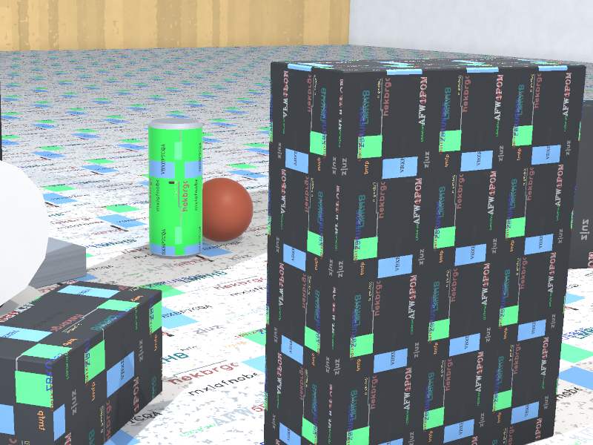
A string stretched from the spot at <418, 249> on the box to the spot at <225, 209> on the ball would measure 521 millimetres.
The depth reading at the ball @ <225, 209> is 1013 millimetres.
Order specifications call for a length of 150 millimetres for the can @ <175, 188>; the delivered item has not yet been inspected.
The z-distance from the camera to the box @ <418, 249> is 511 millimetres.
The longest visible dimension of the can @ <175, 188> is 137 millimetres.
